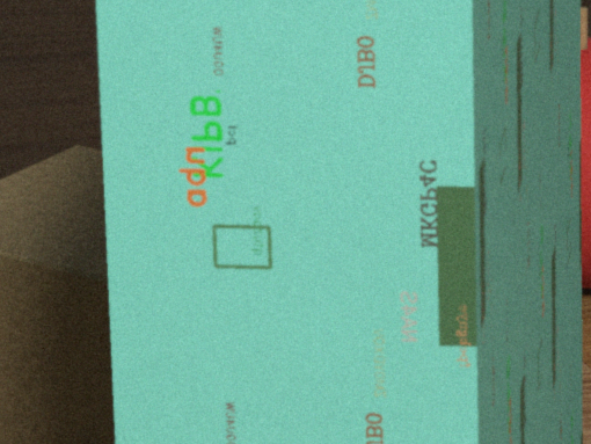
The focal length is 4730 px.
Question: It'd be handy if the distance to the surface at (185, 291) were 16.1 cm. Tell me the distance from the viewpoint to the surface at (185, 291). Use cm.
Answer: approx. 73.6 cm

